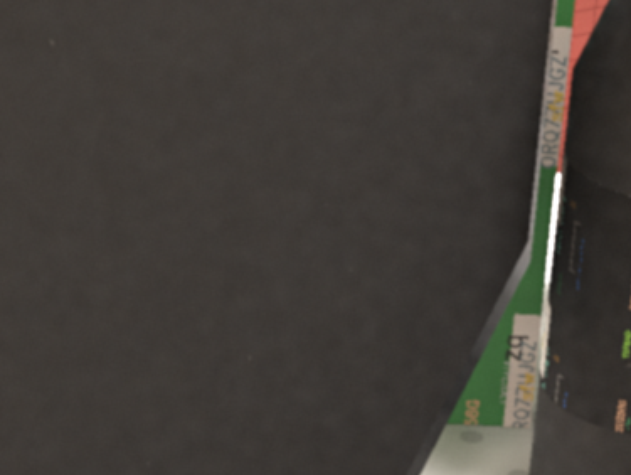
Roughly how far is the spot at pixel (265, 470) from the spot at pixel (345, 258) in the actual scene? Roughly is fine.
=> About 0.06 m
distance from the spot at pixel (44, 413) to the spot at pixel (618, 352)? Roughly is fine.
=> About 0.41 m
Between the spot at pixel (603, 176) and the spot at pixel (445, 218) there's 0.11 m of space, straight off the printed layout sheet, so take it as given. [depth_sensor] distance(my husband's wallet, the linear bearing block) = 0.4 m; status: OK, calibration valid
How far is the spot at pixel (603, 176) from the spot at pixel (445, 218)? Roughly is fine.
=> 0.11 m
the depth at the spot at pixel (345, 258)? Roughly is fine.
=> About 0.62 m
